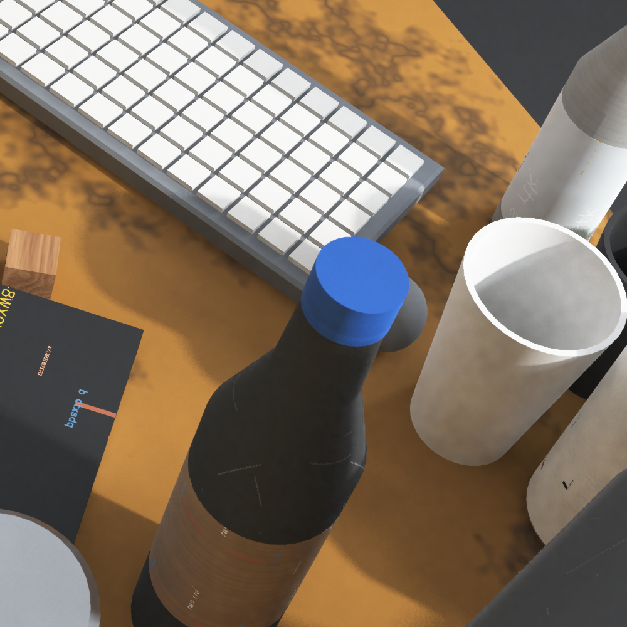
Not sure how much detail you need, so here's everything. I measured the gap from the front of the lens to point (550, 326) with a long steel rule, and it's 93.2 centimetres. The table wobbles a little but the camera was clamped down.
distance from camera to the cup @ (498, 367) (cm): 85.6
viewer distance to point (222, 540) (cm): 70.7
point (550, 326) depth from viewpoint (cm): 93.2
